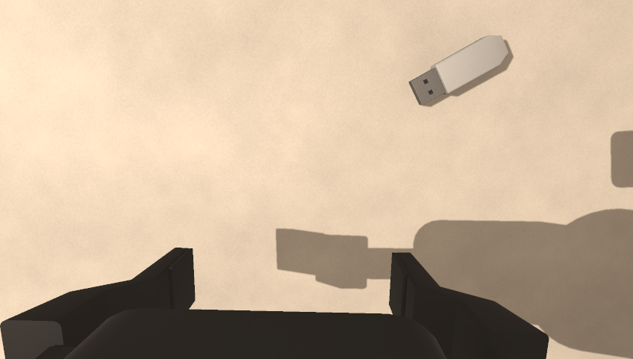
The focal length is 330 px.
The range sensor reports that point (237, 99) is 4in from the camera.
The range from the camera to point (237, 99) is 4in.
